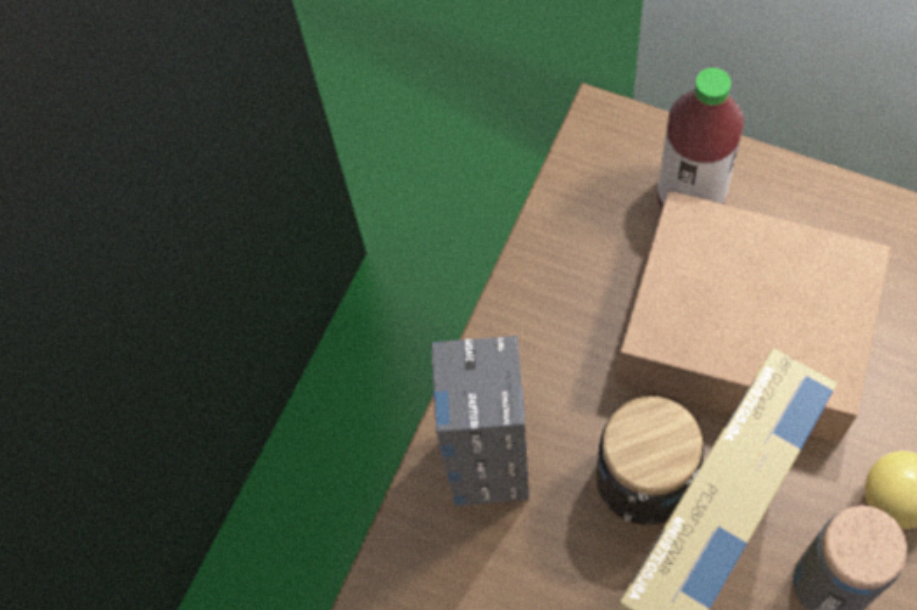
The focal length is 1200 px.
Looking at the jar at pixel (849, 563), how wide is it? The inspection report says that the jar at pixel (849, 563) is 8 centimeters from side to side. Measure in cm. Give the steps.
True size ≈ 8.0 cm, as given
No estimate is needed, so the answer is 8.0 cm.
